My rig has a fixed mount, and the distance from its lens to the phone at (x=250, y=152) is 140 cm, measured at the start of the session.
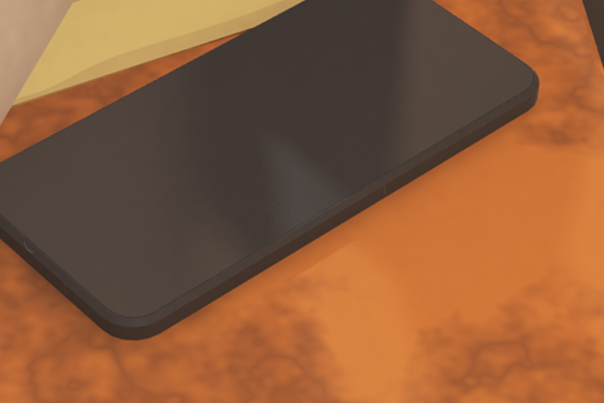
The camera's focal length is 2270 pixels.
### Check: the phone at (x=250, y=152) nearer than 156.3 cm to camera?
yes

